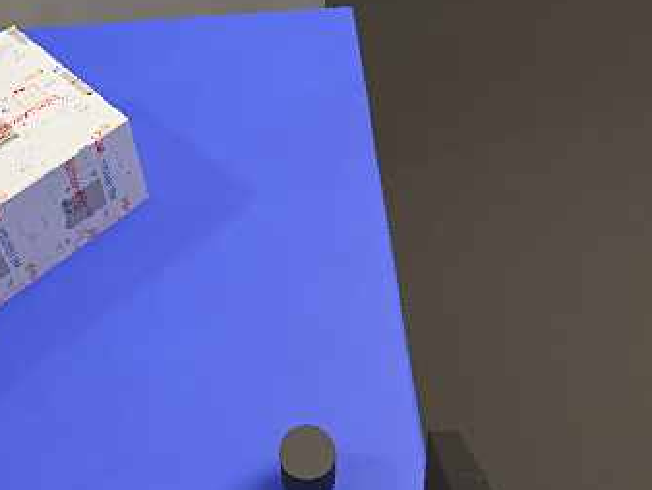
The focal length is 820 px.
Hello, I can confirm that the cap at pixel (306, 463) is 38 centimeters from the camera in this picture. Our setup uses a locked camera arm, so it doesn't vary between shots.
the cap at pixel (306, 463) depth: 38 centimeters
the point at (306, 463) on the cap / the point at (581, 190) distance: 121 centimeters
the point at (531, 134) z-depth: 156 centimeters
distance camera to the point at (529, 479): 119 centimeters
